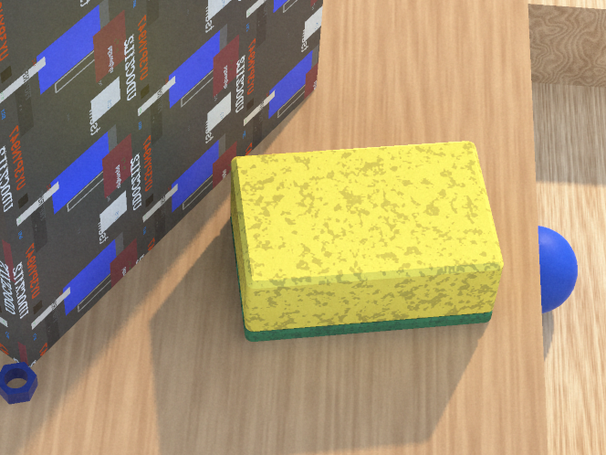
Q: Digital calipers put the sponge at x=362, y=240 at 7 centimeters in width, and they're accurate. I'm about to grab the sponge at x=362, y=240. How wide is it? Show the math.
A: Physical size ≈ 7.0 cm (your figure)
Answer: 7.0 cm
